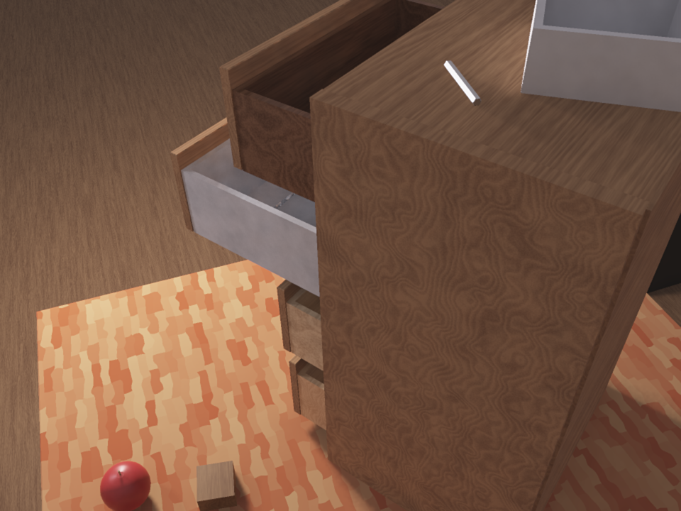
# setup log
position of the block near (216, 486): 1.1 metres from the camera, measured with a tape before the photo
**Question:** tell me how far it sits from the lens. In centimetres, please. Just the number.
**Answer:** 110

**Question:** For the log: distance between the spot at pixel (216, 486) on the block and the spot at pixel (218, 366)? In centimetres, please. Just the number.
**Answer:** 28.4

